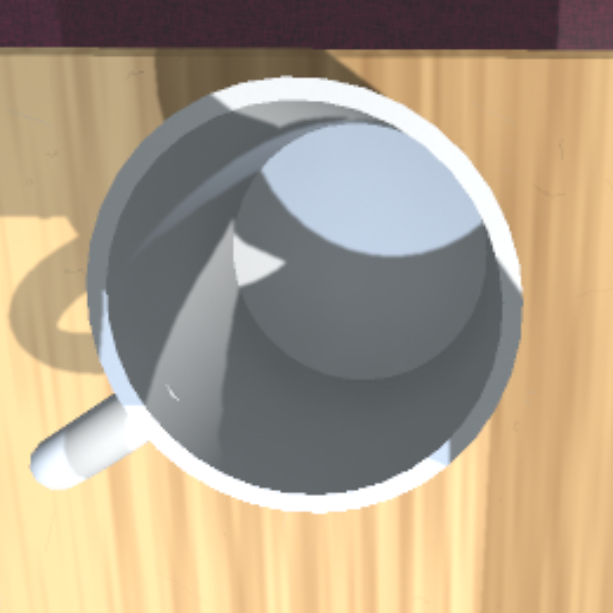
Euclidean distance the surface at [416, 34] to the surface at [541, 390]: 73.2 cm.
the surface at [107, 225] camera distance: 13 cm.
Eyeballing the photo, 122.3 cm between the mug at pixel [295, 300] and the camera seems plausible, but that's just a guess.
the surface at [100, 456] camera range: 14.7 cm.
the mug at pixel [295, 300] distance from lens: 20.3 cm.
